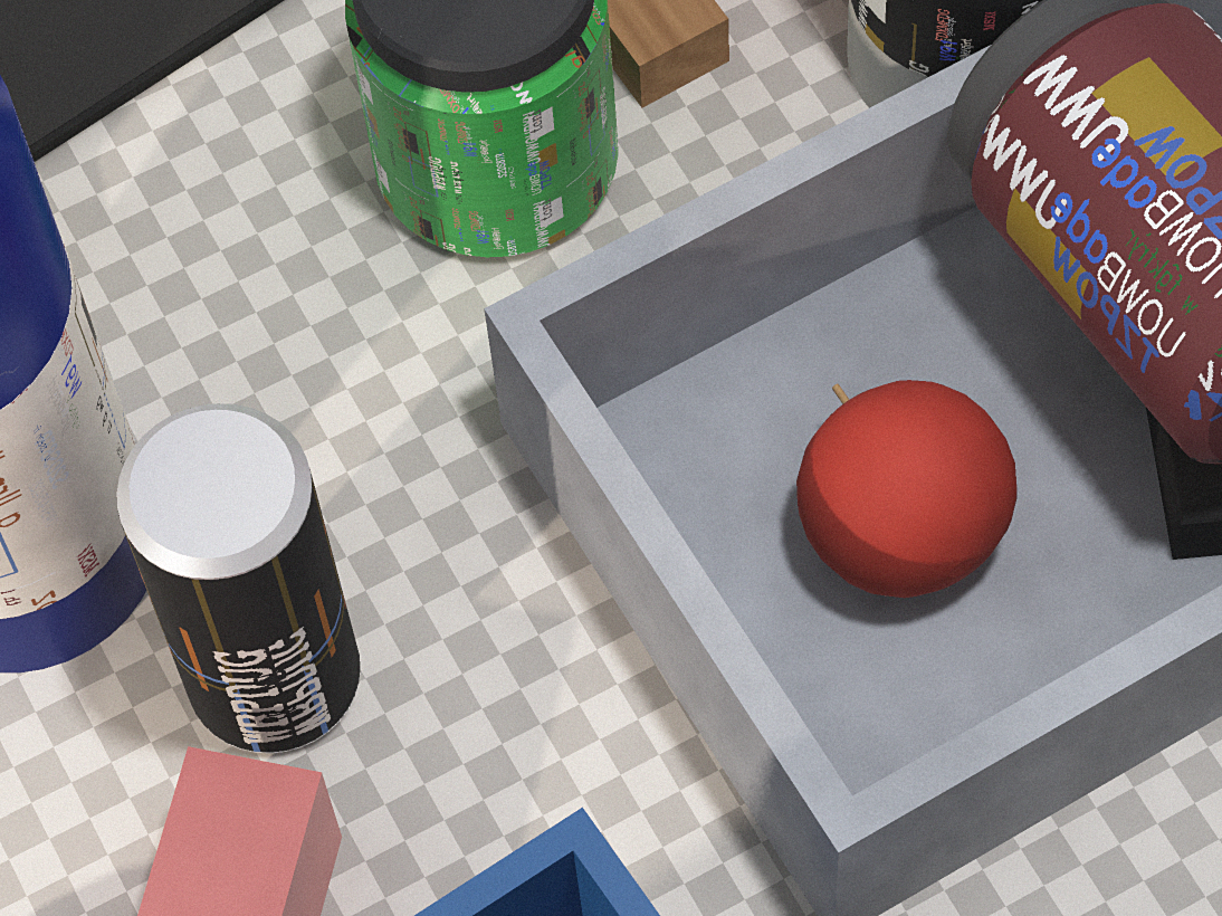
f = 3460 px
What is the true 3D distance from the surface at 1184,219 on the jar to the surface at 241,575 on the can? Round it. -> 28 cm
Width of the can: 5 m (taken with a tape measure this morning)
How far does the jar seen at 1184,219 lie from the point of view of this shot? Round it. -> 98 cm
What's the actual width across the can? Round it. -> 5 m can't be right. It looks like about 5 cm.
